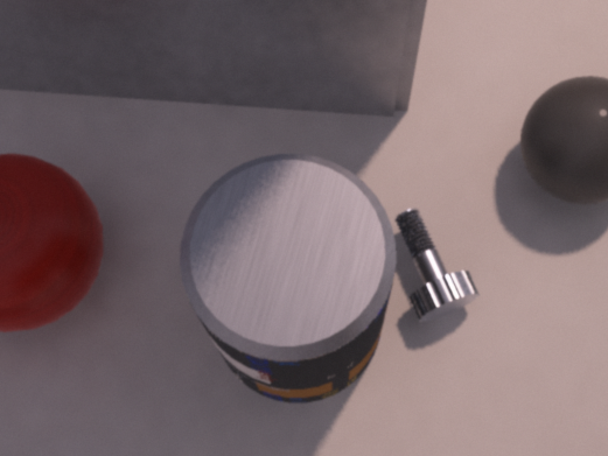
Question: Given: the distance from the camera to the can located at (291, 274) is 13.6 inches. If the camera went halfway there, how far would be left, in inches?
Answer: It works out to 6.8 inches.

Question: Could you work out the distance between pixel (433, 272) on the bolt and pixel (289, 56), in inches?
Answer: The 3D distance between pixel (433, 272) on the bolt and pixel (289, 56) comes to 4.9 inches.

